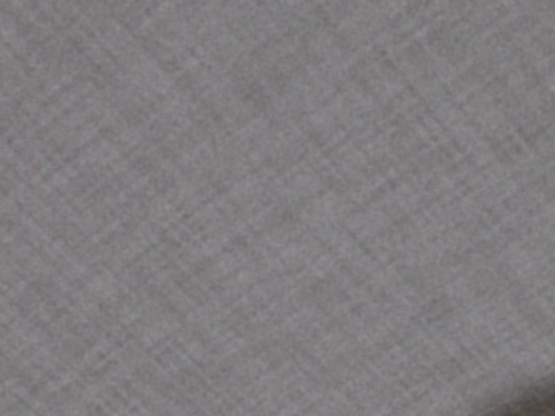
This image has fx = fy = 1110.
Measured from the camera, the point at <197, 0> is 120 mm away.
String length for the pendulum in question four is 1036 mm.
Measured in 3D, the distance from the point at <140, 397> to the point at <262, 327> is 21 mm.
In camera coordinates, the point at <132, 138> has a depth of 129 mm.
